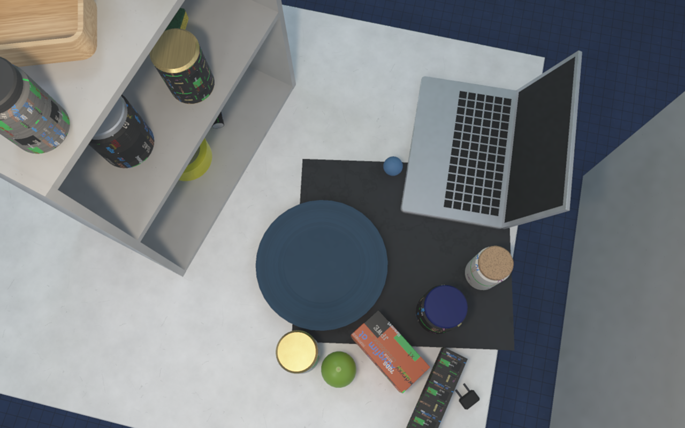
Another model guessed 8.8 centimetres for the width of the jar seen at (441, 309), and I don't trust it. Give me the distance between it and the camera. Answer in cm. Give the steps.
Physical span ≈ 9.9 cm
Endpoints: (423, 328), (460, 291)
Span in pixels = √((460 - 423)² + (328 - 291)²) = 52 px
Focal length ≈ 580 px
Distance from the camera = focal length · physical span / span in pixels = 580 · 9.9 / 52 = 110.4 cm
